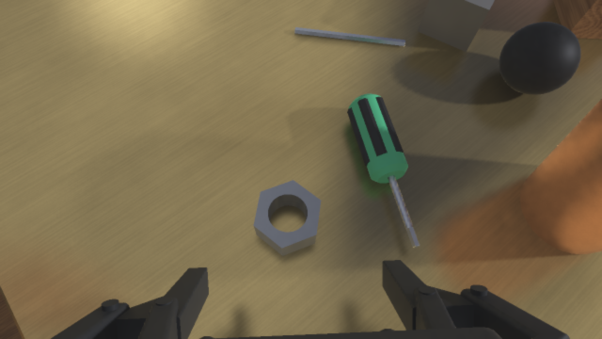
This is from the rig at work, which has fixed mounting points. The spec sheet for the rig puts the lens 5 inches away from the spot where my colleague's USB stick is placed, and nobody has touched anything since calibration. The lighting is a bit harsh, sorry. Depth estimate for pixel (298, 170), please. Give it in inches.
9.1 inches
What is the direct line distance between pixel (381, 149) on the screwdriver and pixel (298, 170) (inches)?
2 inches
